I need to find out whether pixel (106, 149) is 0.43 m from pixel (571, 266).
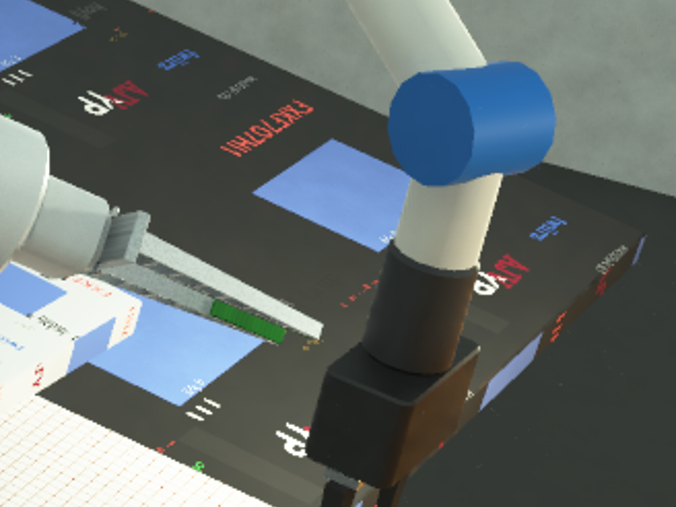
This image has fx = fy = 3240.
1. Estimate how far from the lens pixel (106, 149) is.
Around 2.47 m.
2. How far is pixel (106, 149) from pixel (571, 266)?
Around 0.37 m.
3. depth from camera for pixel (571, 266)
Around 2.52 m.
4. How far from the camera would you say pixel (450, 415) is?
Around 1.66 m.
